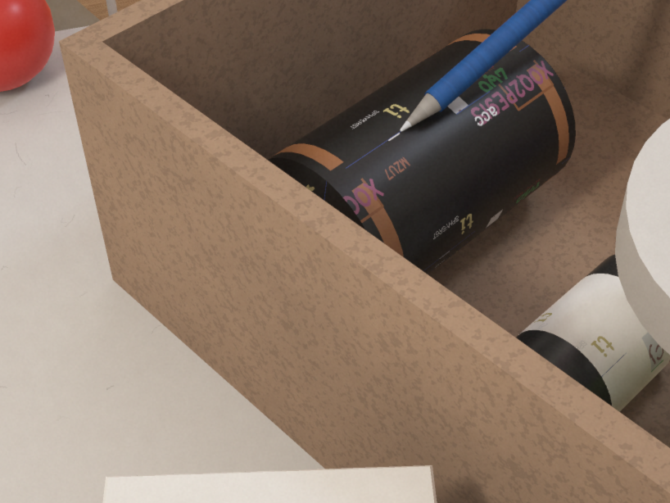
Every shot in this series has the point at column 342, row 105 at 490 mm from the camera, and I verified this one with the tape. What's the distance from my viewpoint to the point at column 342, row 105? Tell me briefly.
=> It's 490 mm away.
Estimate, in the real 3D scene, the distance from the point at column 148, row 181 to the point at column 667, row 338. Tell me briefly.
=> 181 mm
